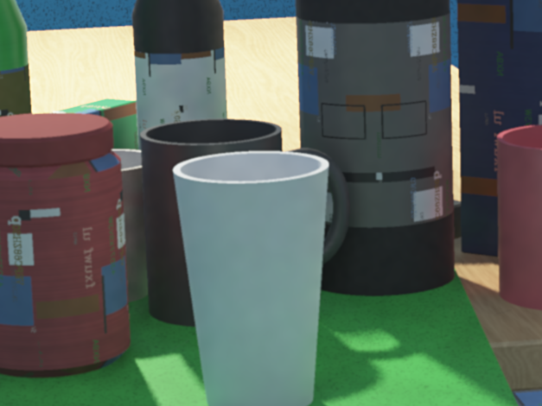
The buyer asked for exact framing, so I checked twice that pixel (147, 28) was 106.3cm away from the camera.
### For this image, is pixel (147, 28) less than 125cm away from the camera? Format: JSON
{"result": true}

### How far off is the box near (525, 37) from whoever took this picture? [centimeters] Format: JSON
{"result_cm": 97.1}

